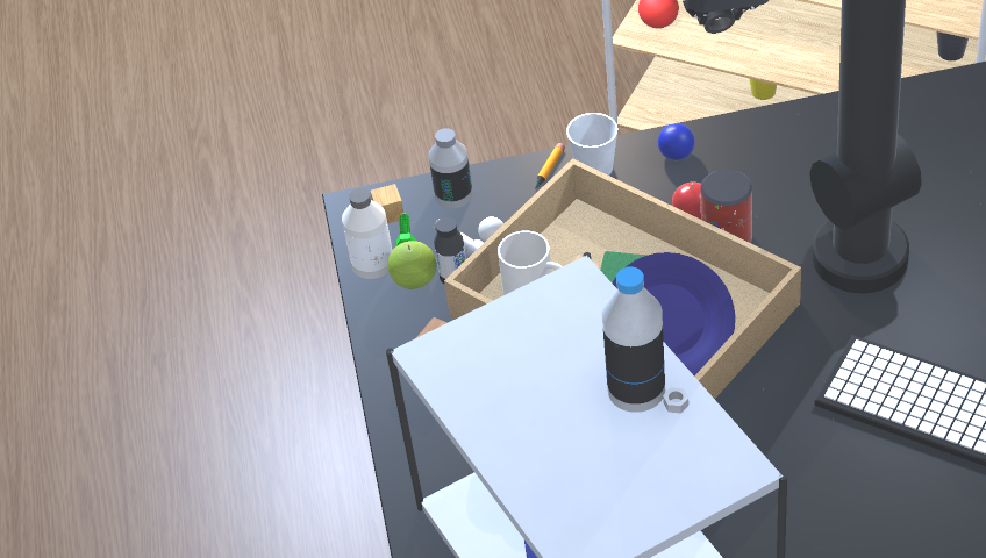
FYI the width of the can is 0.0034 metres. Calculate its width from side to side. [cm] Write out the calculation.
0.0034 metres can't be right, so I'll go by the picture.
Distance from the camera ~ 277.8 cm
Edge pixels: (701, 206), (751, 206)
Size in the image = 751 - 701 = 50 px
Focal length ~ 1950 px
Actual size = distance from the camera * size in the image / focal length = 277.8 * 50 / 1950 = 7.1 cm
